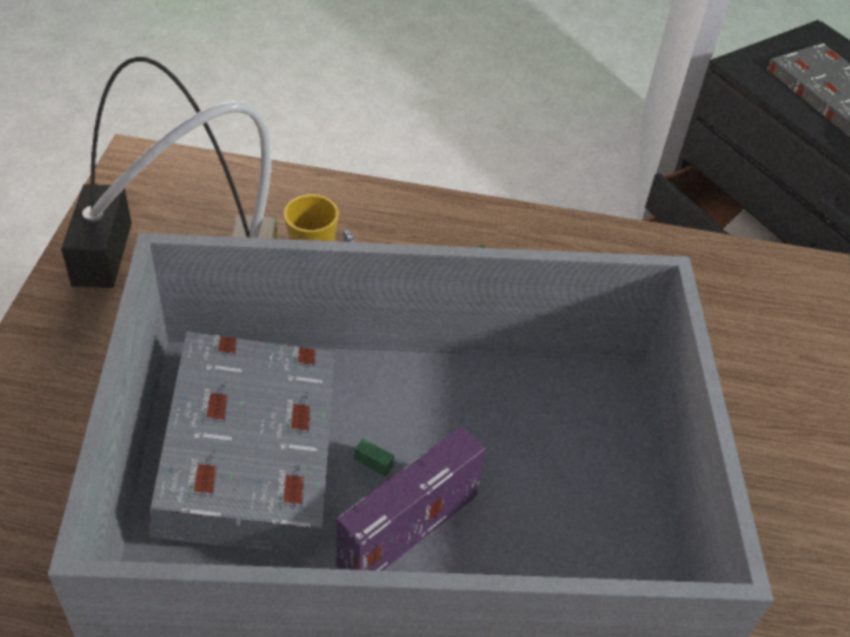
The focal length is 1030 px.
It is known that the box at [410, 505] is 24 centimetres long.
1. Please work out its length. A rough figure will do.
The true length of the box at [410, 505], not its pixel size, is 24 centimetres.
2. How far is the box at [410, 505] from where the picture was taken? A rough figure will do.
Relative to the camera, the box at [410, 505] sits at a depth of 129 centimetres.
